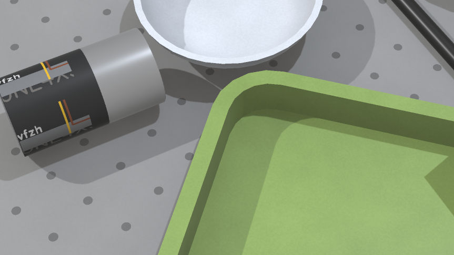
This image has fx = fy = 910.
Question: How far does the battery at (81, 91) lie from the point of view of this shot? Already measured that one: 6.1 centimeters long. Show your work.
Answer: Real span = 6.1 cm (from the question)
Edges: (8, 118), (155, 60)
Span in pixels = √((155 − 8)² + (118 − 60)²) = 158 px
Depth = focal length × real span / span in pixels = 910 × 6.1 / 158 = 35.1 cm
